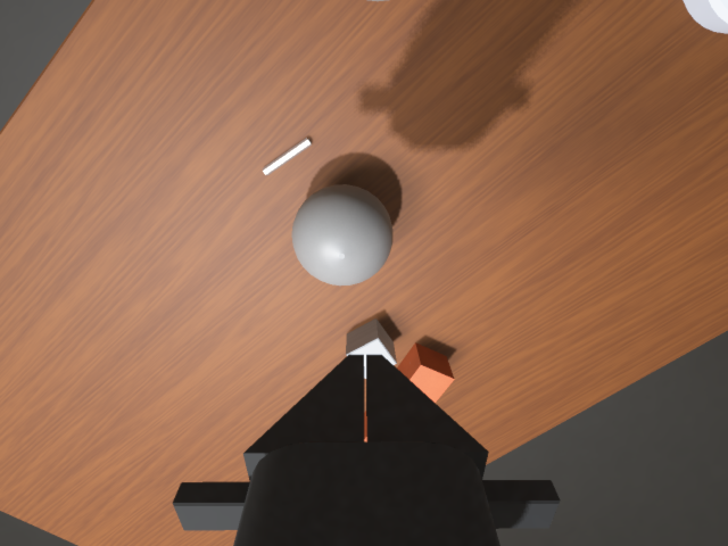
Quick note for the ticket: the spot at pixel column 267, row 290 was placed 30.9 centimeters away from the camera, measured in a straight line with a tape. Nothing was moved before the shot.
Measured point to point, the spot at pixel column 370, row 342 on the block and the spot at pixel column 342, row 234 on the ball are 11 centimeters apart.
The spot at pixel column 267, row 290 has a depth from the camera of 30.9 centimeters.
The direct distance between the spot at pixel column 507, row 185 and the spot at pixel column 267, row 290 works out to 19.8 centimeters.
